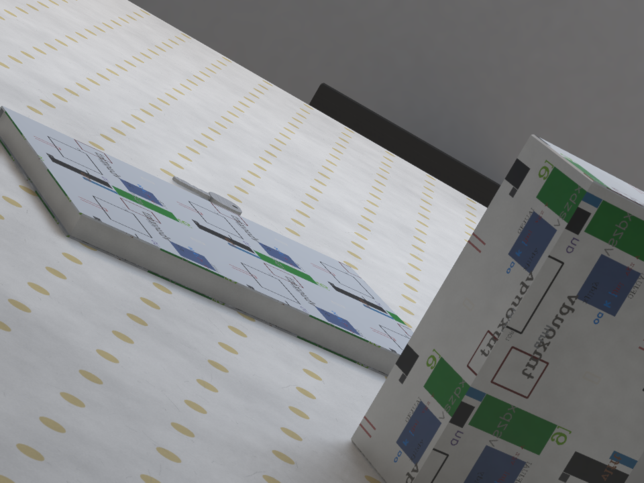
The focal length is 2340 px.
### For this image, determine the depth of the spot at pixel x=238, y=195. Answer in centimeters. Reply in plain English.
It's roughly 146.7 cm from the lens.

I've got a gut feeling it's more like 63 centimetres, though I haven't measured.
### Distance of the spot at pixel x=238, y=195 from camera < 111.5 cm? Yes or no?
No

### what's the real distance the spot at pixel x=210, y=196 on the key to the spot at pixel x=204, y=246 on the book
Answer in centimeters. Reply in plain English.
Around 20.5 cm, point to point.

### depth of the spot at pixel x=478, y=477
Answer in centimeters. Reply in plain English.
Close to 100.3 cm.

